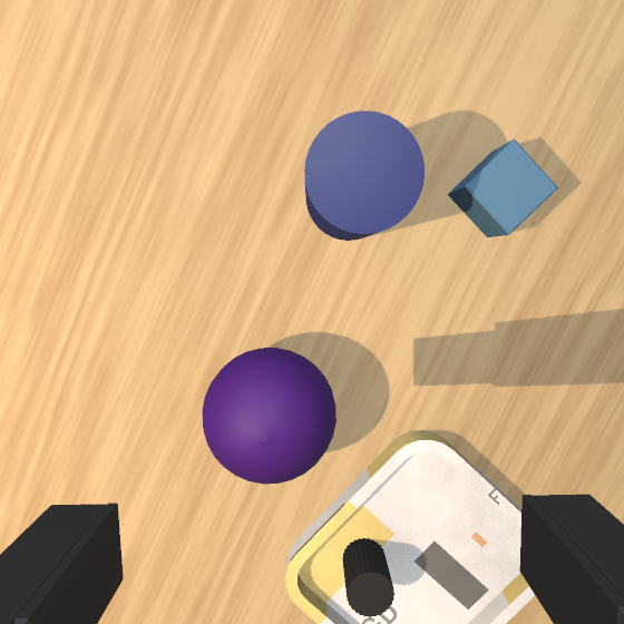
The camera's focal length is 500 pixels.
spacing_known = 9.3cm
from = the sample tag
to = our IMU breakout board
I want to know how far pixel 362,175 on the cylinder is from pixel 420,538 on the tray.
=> About 18.1cm.
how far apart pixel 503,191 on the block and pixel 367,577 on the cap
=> About 17.6cm.
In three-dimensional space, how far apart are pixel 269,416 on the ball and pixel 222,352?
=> About 6.3cm.
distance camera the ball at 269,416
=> About 18.7cm.
